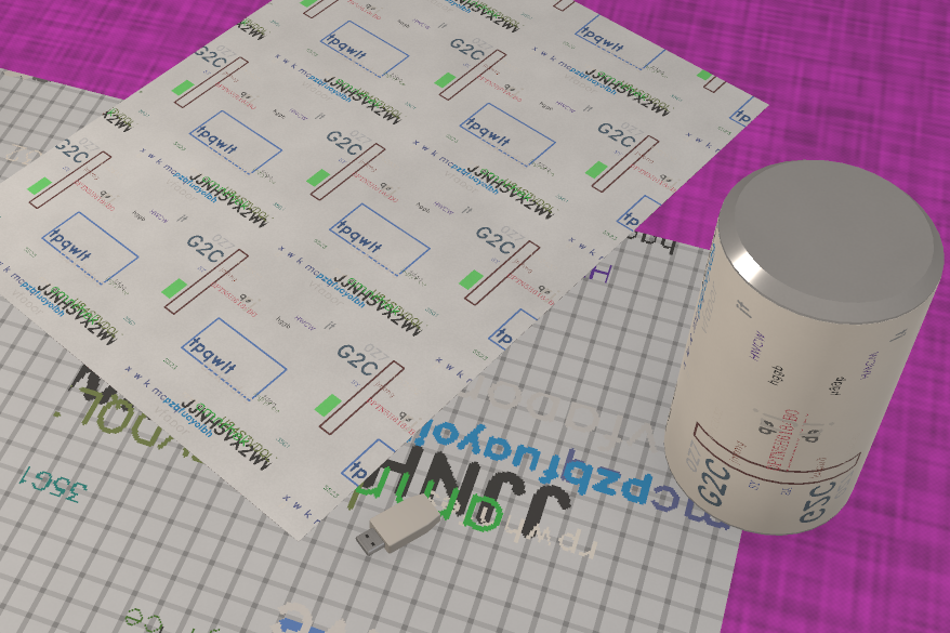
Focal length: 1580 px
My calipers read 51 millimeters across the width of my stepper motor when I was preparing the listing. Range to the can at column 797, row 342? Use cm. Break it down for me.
Actual span ≈ 6.4 cm
Endpoints: (695, 305), (894, 388)
Span in pixels = √((894 - 695)² + (388 - 305)²) = 216 px
Depth = focal length · actual span / span in pixels = 1580 · 6.4 / 216 = 46.8 cm
